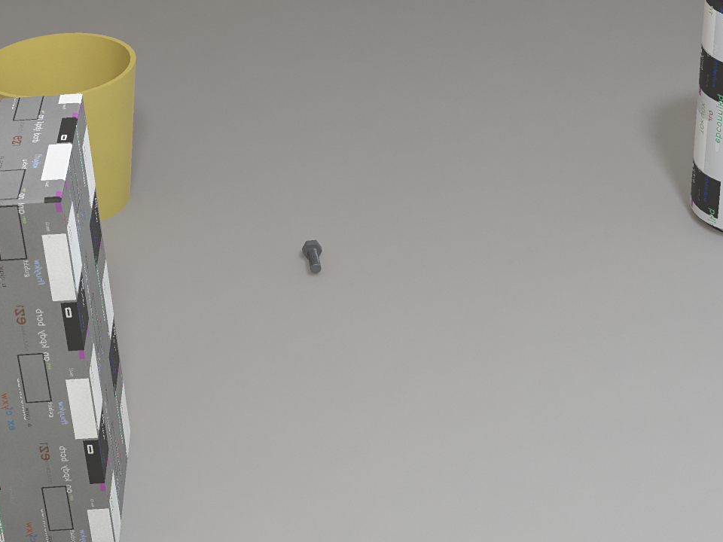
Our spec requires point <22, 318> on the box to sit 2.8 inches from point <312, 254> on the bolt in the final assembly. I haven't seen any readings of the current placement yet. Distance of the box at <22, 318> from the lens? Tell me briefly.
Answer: I'd estimate 25.1 inches.
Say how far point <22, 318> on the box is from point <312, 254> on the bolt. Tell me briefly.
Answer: 11.2 inches or so.
